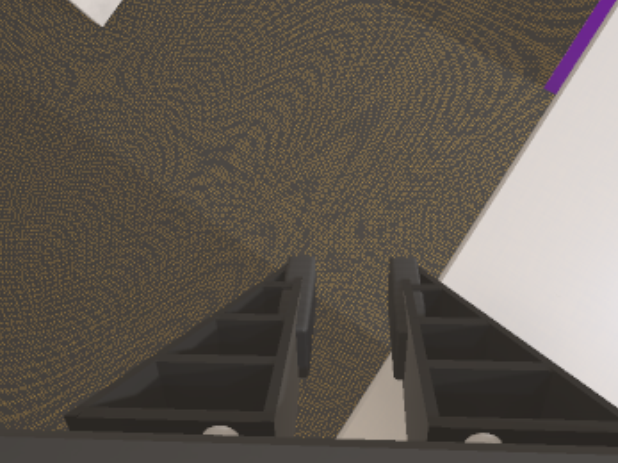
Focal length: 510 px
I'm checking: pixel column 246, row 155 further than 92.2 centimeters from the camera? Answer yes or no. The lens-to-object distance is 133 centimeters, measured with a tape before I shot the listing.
yes
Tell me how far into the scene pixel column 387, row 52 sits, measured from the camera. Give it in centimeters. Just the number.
128.5
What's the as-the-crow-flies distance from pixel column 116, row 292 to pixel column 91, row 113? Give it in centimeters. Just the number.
51.2
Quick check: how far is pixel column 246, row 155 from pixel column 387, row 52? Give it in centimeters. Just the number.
45.7
